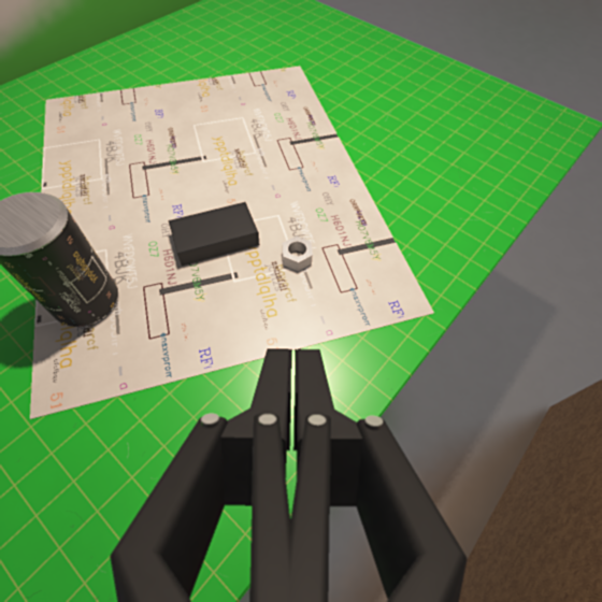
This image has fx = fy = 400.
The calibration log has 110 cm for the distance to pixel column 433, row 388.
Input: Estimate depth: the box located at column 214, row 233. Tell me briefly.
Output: That's 42.2 cm.
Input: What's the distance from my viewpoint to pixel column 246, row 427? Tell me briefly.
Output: The depth is 10.3 cm.
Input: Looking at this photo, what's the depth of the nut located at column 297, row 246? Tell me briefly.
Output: The camera is 43.4 cm from the nut located at column 297, row 246.
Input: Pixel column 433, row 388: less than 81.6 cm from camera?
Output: No.
